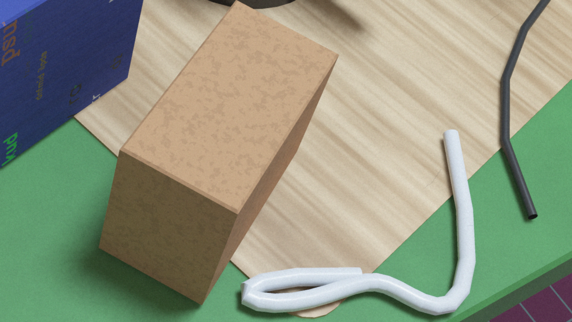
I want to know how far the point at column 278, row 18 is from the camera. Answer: around 43.2cm
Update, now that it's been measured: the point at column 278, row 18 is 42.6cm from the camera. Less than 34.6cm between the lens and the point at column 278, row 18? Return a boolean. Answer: false
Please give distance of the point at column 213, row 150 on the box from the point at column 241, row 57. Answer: around 3.9cm
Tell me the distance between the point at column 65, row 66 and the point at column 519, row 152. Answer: around 18.3cm
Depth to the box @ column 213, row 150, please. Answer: around 30.7cm
